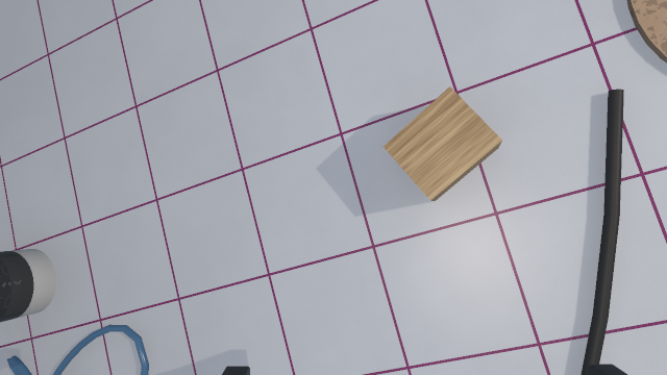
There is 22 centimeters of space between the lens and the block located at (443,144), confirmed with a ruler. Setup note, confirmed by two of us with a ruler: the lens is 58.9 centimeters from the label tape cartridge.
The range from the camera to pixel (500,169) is 24 centimeters.
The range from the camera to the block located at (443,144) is 22 centimeters.
